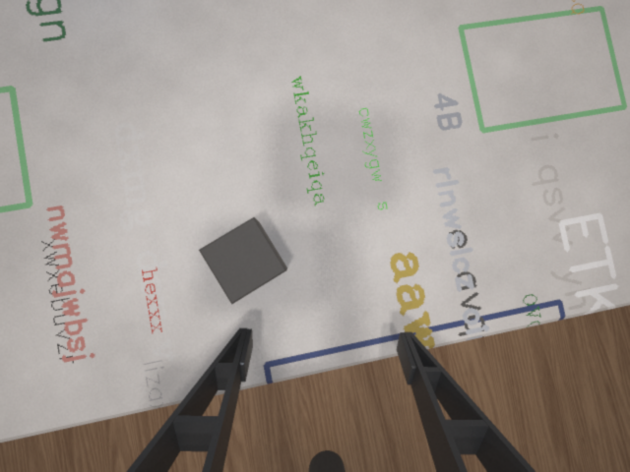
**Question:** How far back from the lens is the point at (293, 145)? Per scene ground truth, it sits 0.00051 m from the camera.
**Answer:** About 0.155 m, going by the photo. Is 0.00051 m a typo?

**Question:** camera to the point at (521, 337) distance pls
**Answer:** 0.878 m

